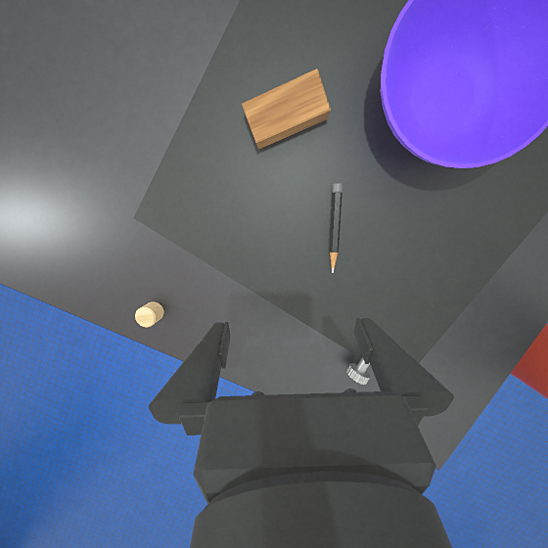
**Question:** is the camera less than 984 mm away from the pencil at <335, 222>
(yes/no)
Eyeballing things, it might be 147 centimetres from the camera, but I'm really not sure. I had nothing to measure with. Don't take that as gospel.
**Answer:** yes

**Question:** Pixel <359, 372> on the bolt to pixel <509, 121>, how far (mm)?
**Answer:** 261 mm

